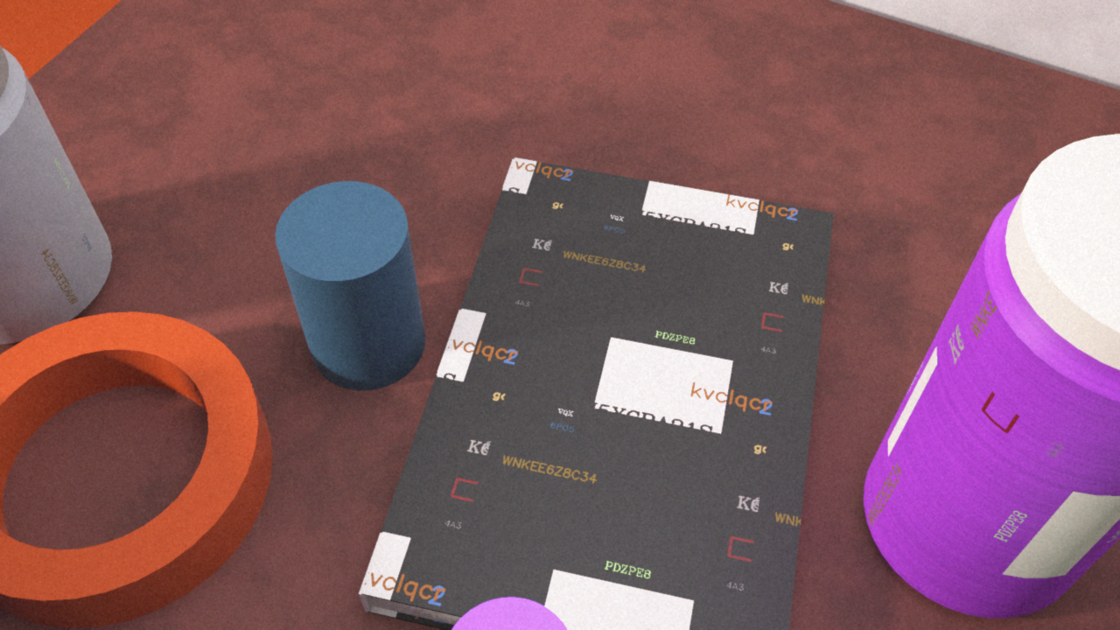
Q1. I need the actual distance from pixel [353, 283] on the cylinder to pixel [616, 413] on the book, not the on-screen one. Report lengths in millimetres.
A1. 101mm

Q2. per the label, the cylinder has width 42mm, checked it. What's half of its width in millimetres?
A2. 21mm

